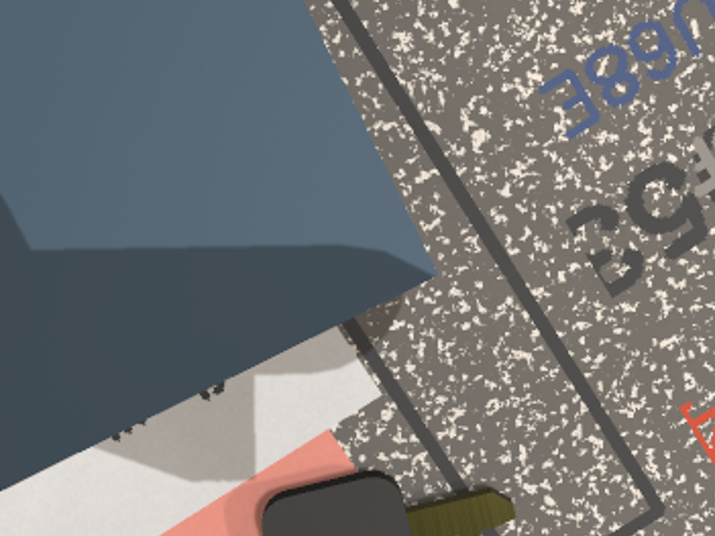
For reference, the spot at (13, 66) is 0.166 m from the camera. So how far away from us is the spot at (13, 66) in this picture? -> 0.166 m.
